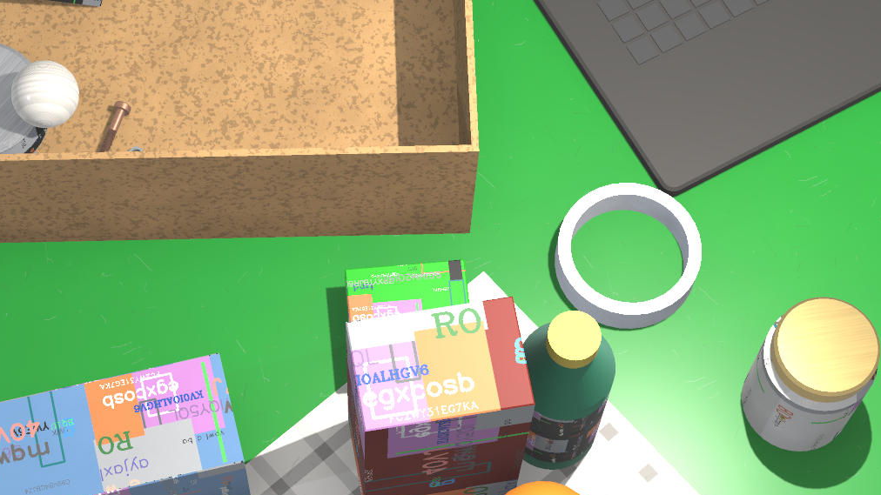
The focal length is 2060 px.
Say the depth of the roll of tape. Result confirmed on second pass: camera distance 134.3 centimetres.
134.3 centimetres
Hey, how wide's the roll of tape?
approximately 9.1 centimetres
